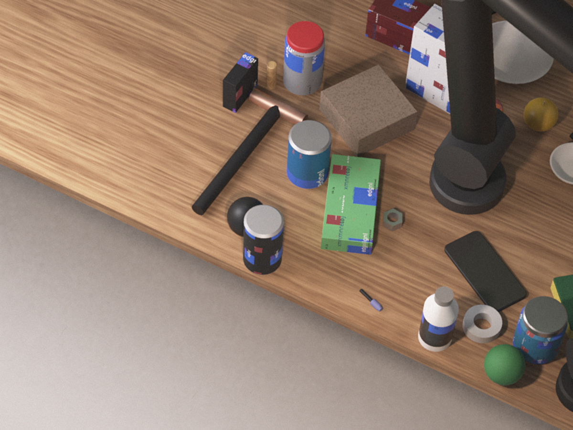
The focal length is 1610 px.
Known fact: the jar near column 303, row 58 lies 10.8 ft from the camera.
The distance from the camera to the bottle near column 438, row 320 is 9.8 ft.
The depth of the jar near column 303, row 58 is 10.8 ft.
